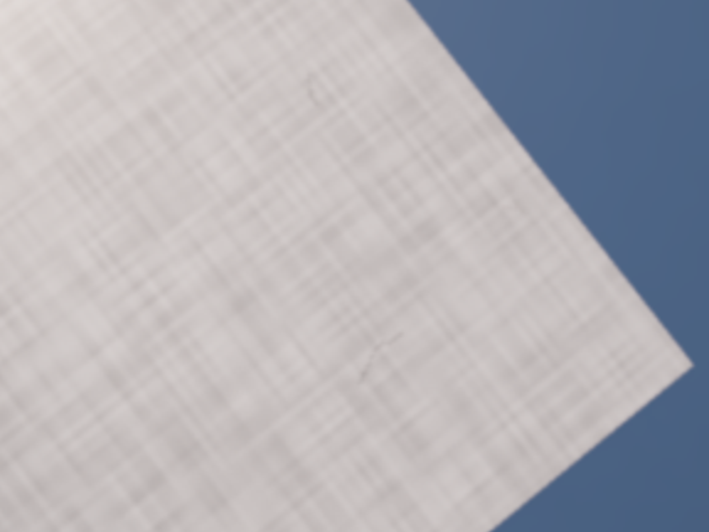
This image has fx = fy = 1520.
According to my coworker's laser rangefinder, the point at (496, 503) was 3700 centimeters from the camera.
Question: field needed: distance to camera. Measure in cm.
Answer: That 3700 centimeters doesn't fit this picture. I'd estimate 29.3 centimeters.

